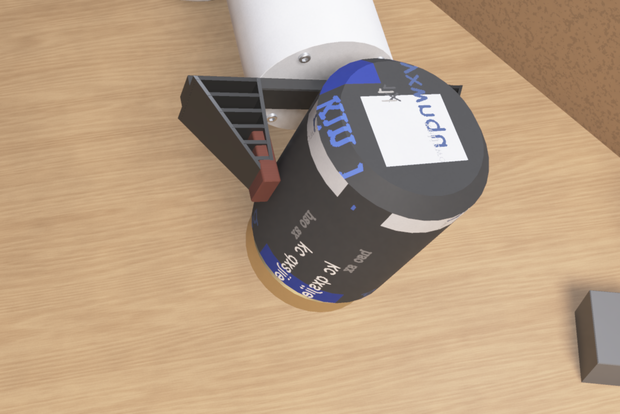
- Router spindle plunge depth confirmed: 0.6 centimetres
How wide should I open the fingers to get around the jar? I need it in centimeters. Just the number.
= 6.4
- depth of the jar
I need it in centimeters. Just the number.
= 23.4
